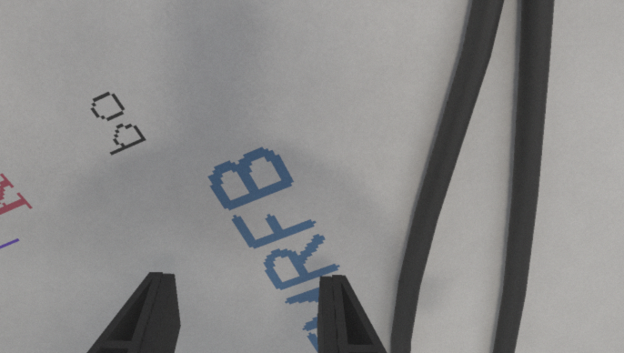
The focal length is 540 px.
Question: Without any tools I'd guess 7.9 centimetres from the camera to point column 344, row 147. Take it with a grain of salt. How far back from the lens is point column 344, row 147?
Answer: 11 centimetres.

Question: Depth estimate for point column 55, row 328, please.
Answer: 13.3 centimetres.

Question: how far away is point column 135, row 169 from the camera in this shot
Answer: 10.9 centimetres.

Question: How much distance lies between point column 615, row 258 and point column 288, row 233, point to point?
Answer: 7.6 centimetres.

